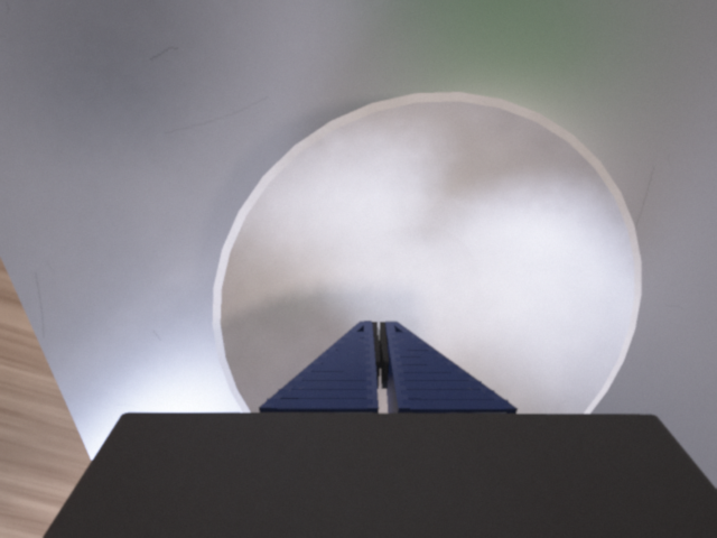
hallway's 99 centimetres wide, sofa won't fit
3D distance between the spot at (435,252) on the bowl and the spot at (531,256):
4.8 centimetres.
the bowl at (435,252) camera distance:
18.8 centimetres.
